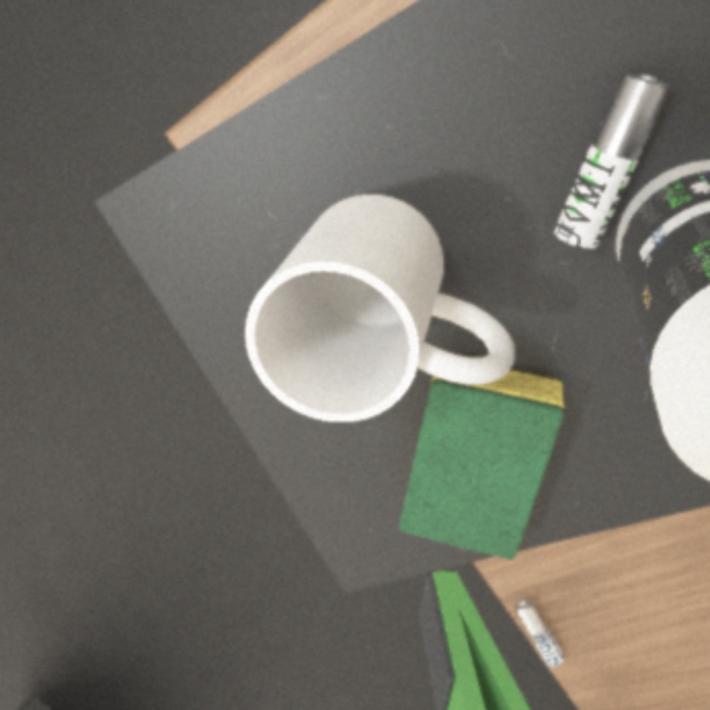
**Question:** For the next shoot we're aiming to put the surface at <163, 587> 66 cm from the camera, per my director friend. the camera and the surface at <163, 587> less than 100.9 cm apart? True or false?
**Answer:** false

